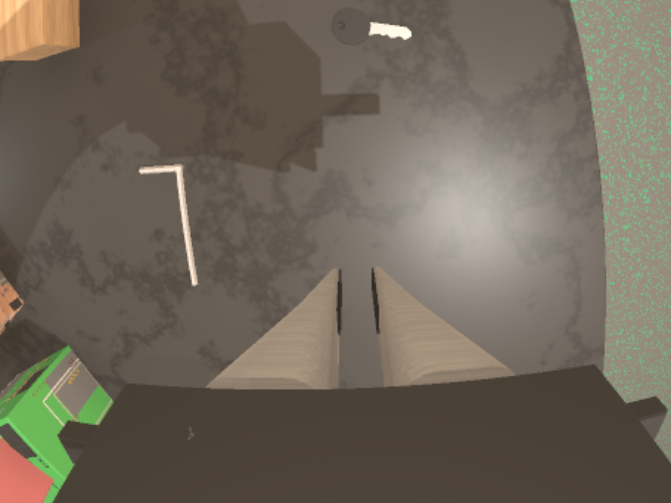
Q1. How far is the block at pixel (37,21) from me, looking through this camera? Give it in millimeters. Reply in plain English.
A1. The block at pixel (37,21) sits about 156 mm away.

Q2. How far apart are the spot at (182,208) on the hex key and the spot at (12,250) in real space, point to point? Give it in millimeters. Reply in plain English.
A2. Looks like 151 mm.

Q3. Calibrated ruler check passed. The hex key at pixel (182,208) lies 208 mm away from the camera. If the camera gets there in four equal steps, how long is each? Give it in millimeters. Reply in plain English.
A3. That would be 52 mm.

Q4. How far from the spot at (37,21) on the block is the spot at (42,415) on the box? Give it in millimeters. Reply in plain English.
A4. I get 217 mm.

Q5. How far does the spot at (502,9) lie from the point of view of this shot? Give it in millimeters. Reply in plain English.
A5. The depth is 167 mm.

